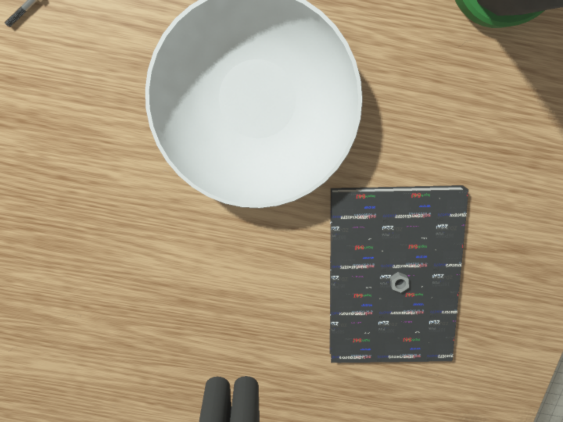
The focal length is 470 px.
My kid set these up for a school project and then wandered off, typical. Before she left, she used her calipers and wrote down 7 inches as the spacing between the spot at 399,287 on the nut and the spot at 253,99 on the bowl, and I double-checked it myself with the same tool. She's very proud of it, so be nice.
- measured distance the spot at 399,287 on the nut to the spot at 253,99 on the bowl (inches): 7
